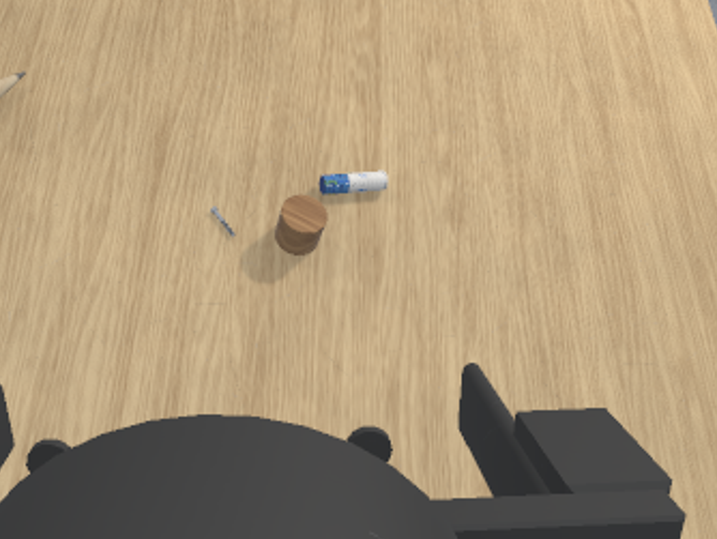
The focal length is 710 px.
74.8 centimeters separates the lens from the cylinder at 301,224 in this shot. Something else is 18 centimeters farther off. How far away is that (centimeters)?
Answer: 92.8 centimeters
